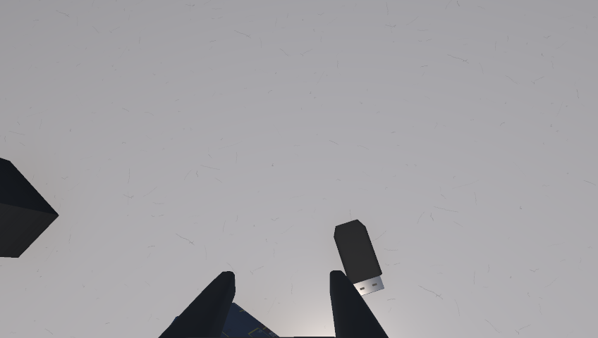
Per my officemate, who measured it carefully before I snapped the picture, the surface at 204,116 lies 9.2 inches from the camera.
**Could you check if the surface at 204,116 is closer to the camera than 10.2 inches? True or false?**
true

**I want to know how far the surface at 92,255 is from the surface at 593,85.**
11.7 inches

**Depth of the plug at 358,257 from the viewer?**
7.6 inches

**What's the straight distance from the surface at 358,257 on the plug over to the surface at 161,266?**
4.3 inches

